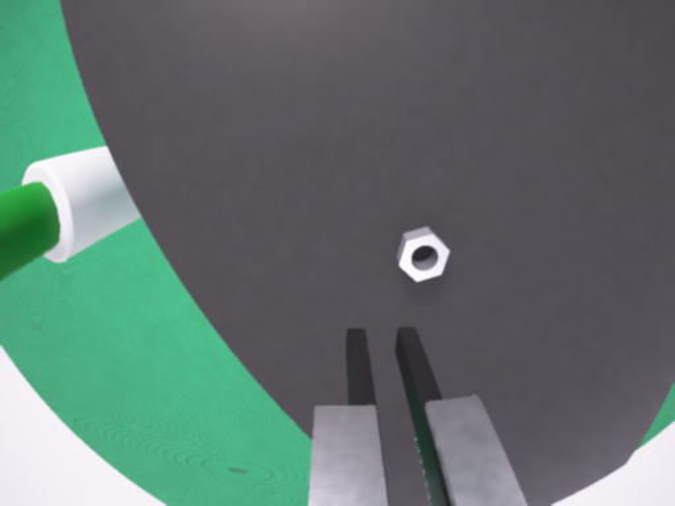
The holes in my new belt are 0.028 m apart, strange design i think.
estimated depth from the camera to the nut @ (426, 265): 0.173 m
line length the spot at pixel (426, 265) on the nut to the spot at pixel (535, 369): 0.162 m
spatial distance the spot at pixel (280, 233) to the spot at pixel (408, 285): 0.086 m
